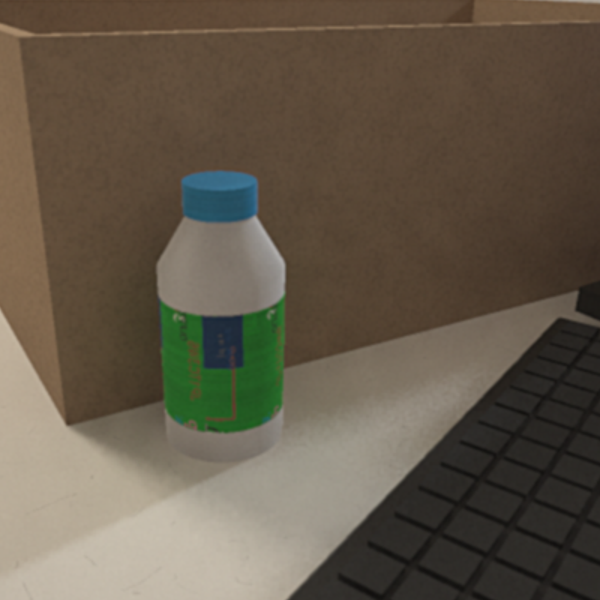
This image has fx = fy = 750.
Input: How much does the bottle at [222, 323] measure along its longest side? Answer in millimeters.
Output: 122 mm
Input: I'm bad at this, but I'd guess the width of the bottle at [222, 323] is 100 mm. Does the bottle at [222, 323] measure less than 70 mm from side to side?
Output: yes
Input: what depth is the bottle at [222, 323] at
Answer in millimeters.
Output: 297 mm
